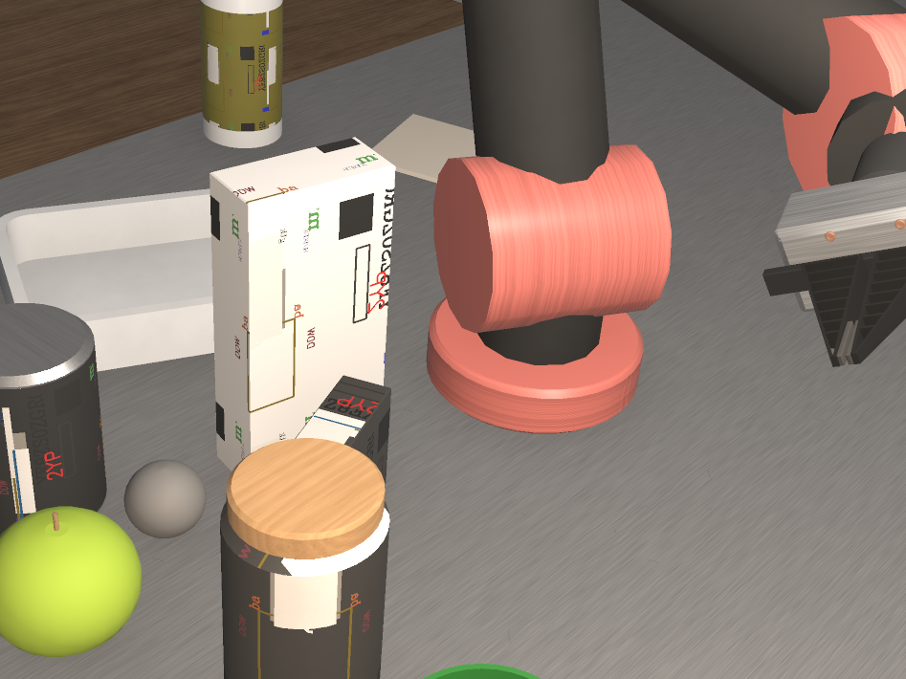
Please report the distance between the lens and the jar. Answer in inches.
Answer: 23.8 inches
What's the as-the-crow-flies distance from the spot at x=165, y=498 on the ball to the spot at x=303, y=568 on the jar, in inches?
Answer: 7.4 inches
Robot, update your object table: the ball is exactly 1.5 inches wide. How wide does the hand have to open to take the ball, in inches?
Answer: 1.5 inches
